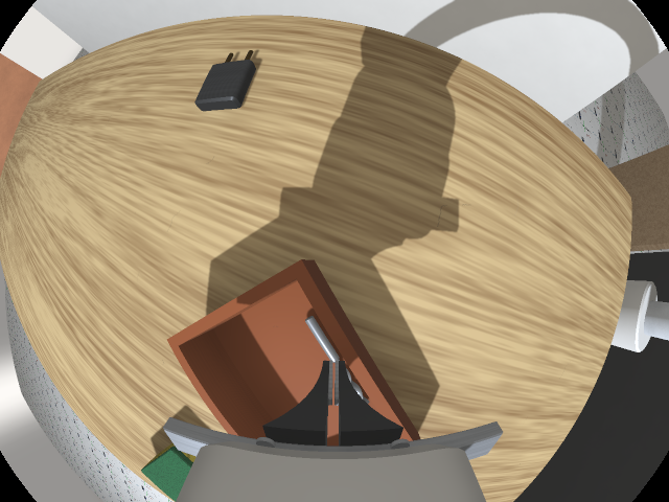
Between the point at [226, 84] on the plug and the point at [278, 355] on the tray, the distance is 190 mm.
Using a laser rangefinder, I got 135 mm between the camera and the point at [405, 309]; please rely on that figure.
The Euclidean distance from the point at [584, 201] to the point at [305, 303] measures 250 mm.
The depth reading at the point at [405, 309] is 135 mm.
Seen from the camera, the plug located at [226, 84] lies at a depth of 132 mm.
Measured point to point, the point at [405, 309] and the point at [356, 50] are 193 mm apart.
